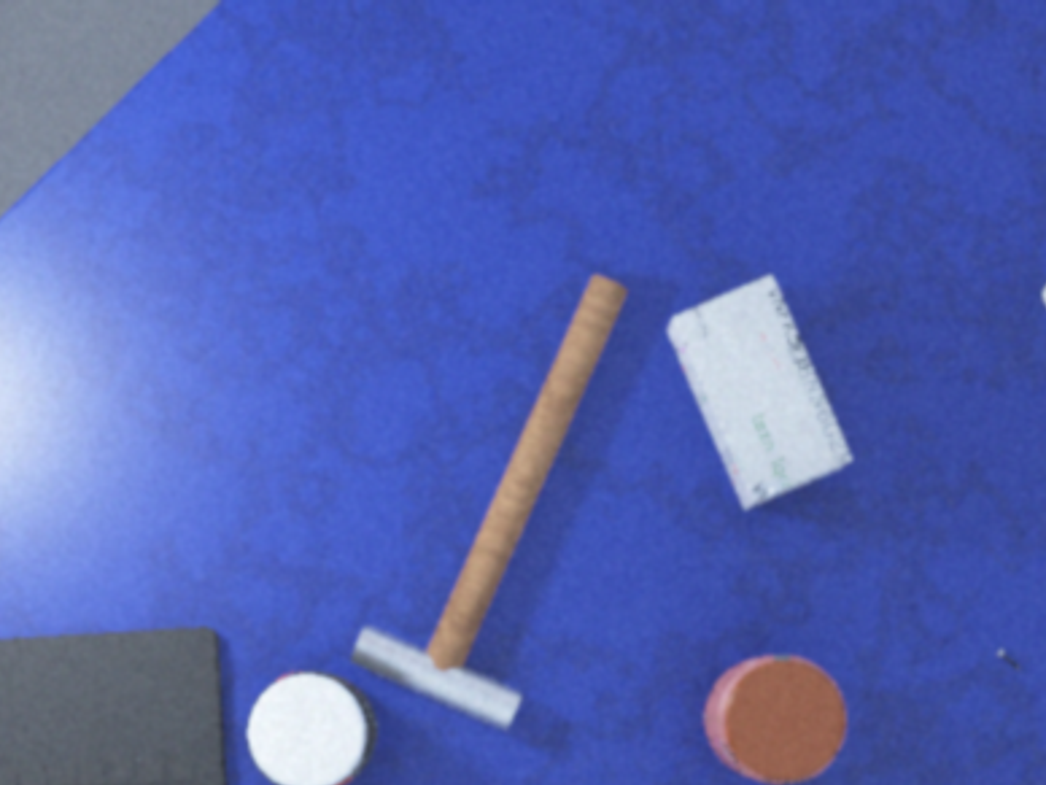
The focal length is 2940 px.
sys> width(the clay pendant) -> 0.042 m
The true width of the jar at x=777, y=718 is 0.08 m.
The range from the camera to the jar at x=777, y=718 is 1.77 m.
